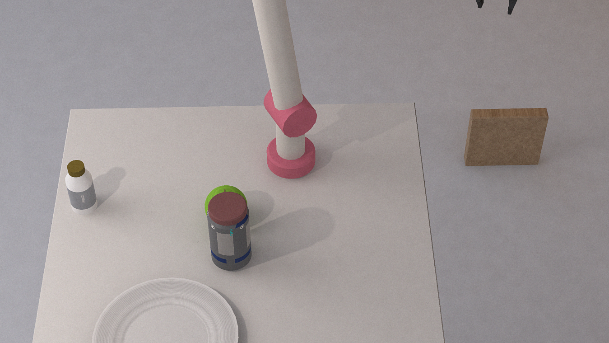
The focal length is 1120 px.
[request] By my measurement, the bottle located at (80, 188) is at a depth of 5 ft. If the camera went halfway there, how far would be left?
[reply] 2.5 ft
